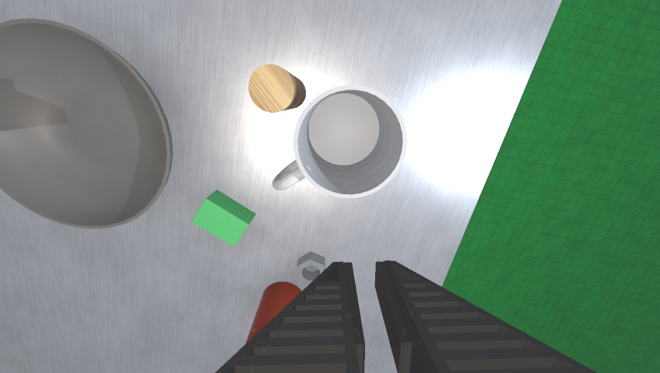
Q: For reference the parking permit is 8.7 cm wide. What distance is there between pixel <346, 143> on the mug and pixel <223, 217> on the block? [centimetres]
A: 14.7
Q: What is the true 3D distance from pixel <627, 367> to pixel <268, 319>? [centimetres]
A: 218.5
